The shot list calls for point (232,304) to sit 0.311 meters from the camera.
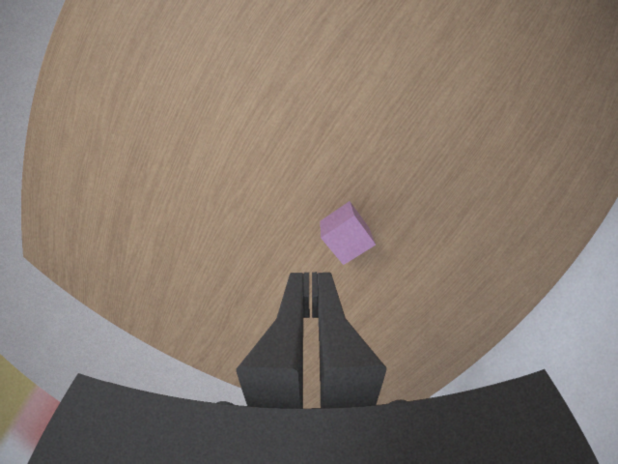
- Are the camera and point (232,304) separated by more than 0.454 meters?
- No.
